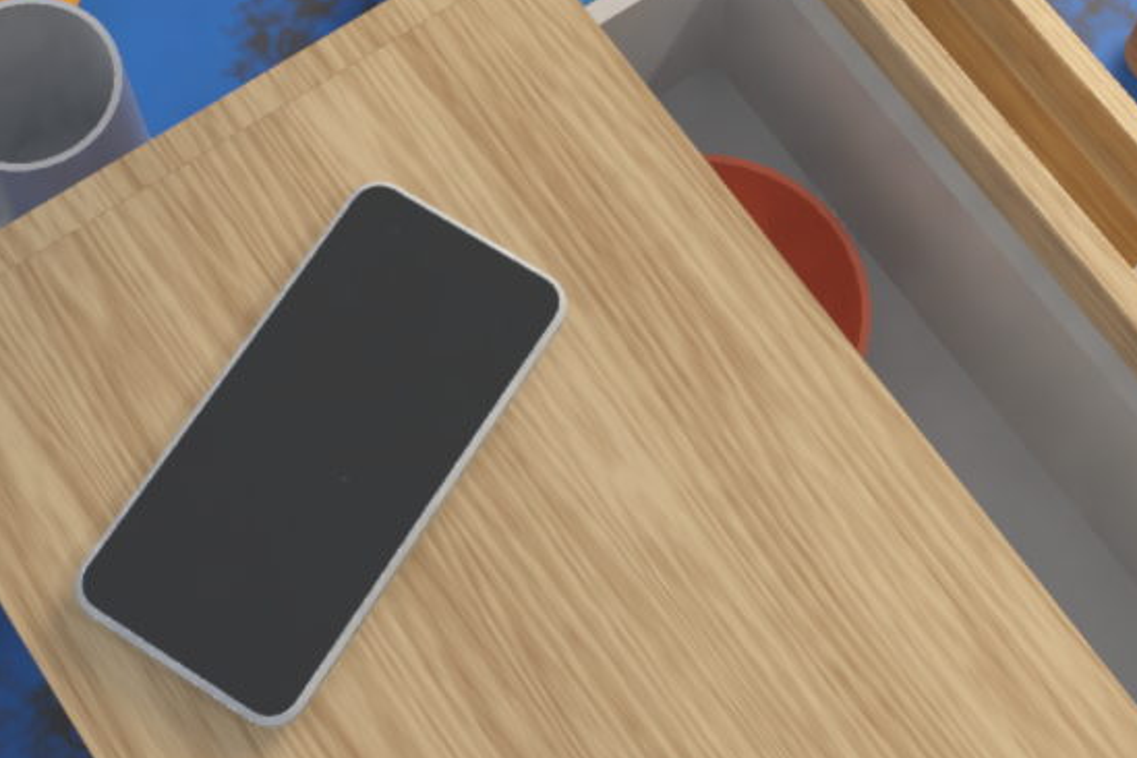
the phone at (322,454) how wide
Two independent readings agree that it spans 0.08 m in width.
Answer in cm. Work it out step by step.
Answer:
Physical size = 8.0 cm, as given
There's nothing to calculate: the width is 8.0 cm.
